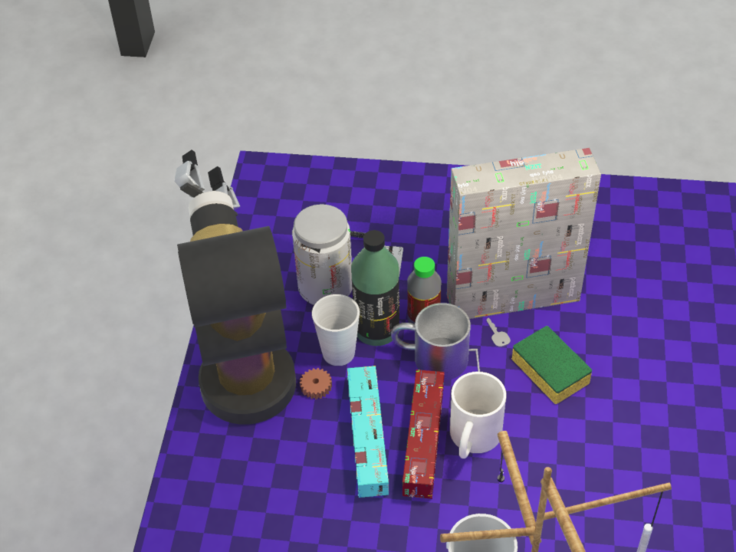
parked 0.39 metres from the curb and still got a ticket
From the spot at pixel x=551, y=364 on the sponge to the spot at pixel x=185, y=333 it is 1.29 metres.
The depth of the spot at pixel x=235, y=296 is 1.49 metres.
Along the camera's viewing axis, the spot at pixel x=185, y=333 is 2.87 metres out.
